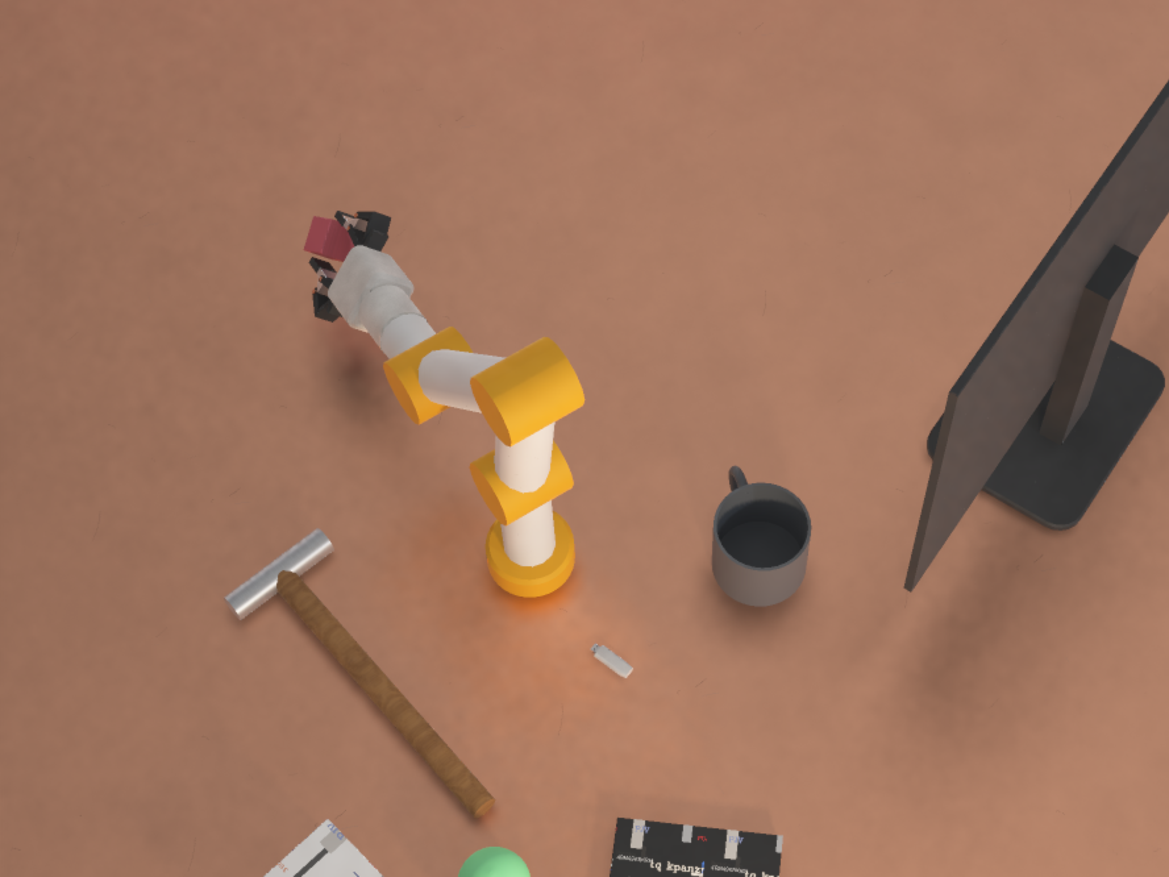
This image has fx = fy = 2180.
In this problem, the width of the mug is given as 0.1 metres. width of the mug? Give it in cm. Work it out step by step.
Physical size = 10.0 cm (given)
No estimate is needed, so the answer is 10.0 cm.
